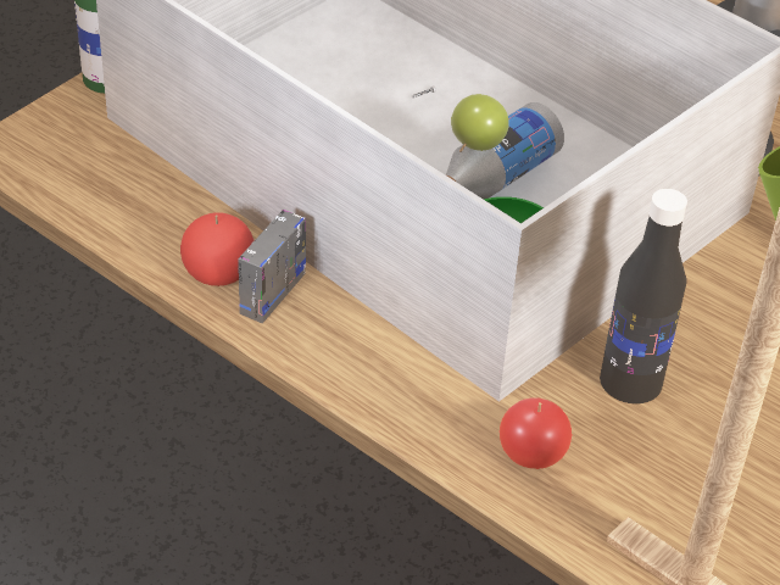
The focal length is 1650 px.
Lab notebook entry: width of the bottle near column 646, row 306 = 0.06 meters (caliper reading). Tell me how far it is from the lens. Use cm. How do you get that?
Actual size = 6.0 cm (as stated)
Opposite edges: (617, 288), (681, 303)
Size in the image = √((681 − 617)² + (303 − 288)²) = 66 px
Distance = focal length × actual size ÷ size in the image = 1650 × 6.0 ÷ 66 = 150.0 cm
